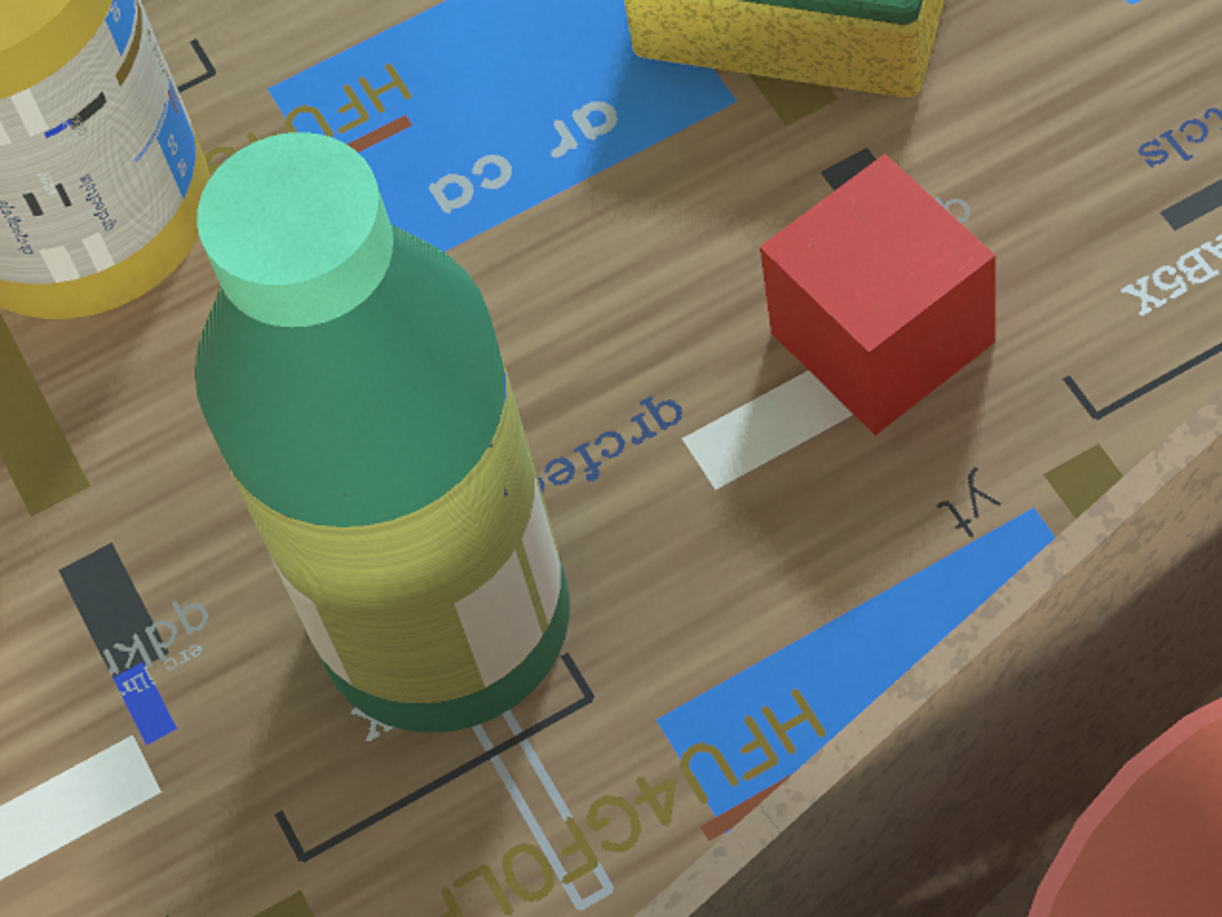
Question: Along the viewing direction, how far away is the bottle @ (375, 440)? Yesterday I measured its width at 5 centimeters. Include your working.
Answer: True span: about 5.0 cm (as stated)
Endpoints: (234, 477), (508, 386)
Span in pixels = sqrt((508 - 234)^2 + (477 - 386)^2) = 289 px
Focal length: about 2840 px
Depth = focal length * true span / span in pixels = 2840 * 5.0 / 289 = 49.1 cm
